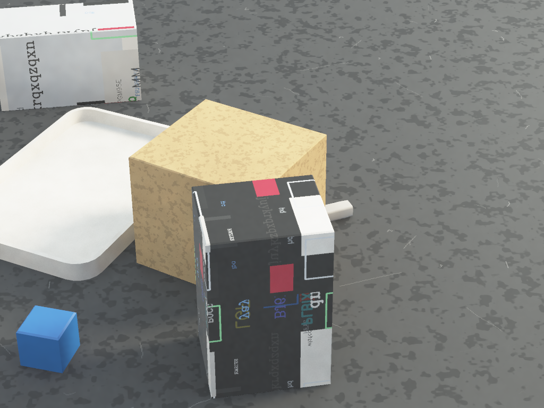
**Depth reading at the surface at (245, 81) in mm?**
1177 millimetres

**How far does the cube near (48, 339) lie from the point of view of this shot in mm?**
828 millimetres

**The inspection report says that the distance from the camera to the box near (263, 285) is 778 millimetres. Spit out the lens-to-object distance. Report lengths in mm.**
778 millimetres

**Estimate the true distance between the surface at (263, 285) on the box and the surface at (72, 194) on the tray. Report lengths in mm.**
287 millimetres

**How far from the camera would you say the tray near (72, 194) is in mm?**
1016 millimetres

